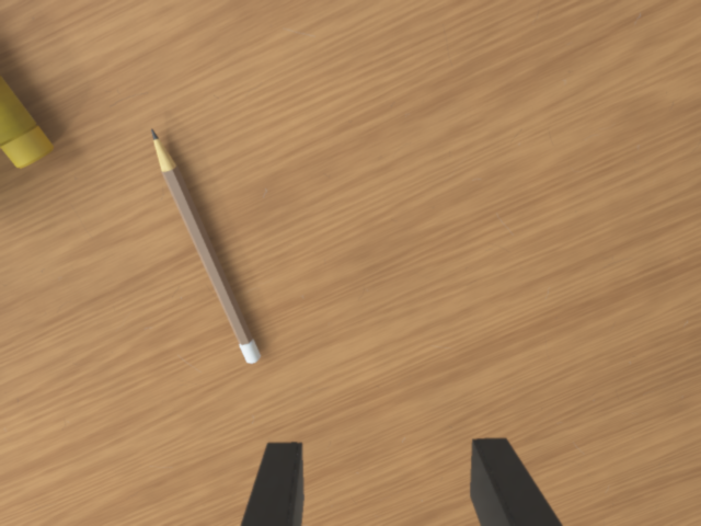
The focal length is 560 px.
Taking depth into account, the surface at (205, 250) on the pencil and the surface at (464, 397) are 0.17 m apart.
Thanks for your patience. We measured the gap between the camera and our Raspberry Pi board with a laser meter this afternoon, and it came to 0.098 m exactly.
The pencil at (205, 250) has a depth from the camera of 0.25 m.
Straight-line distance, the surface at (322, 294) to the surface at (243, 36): 0.122 m.
